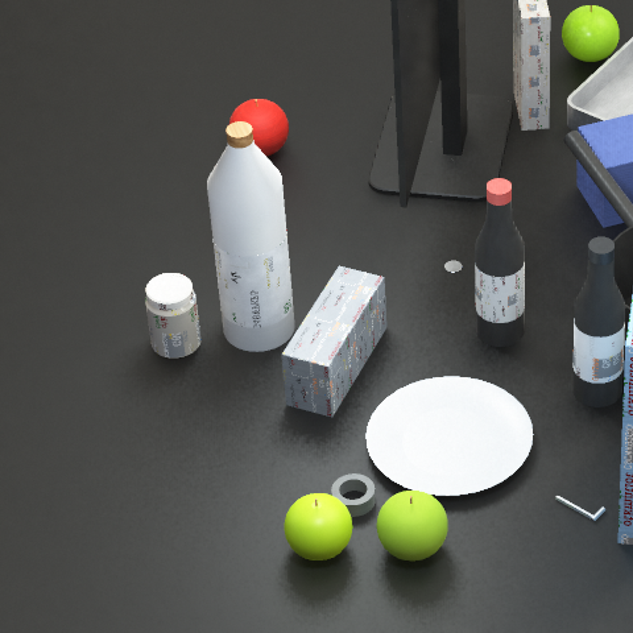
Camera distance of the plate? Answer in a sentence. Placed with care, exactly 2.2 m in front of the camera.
The depth of the plate is 2.2 m.
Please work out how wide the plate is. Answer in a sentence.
The physical width of the plate comes out to 0.15 m.
